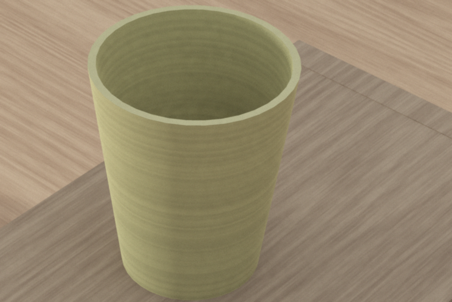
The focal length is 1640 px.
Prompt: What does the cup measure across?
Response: approximately 6.9 centimeters

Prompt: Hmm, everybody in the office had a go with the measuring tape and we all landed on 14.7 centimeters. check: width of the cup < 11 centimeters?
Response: no

